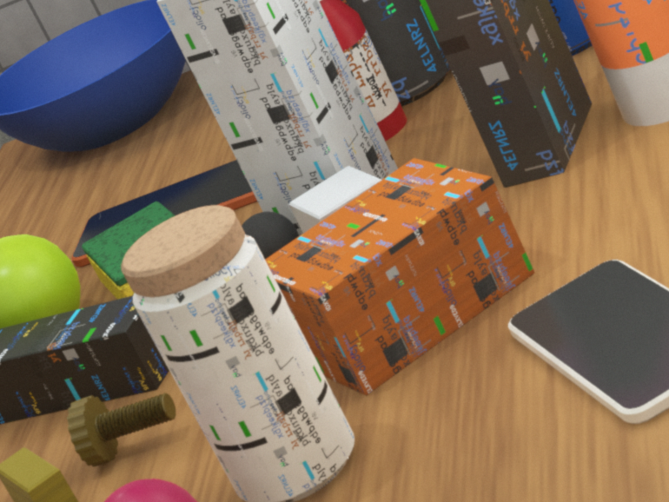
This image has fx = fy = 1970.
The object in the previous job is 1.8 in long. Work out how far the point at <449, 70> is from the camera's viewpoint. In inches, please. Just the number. 55.7
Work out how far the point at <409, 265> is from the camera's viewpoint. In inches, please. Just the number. 41
